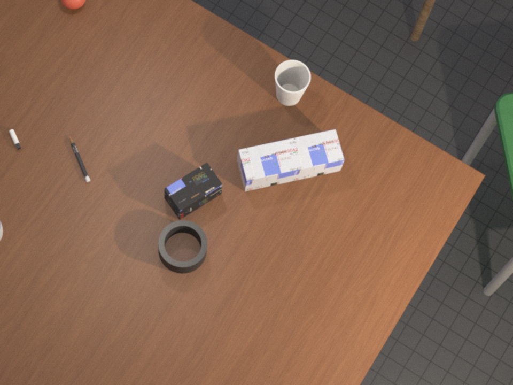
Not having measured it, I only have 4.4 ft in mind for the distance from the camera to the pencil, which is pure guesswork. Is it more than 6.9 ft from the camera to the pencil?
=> yes
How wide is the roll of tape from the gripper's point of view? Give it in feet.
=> about 0.3 ft
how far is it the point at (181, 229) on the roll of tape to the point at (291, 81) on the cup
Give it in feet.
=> about 1.4 ft
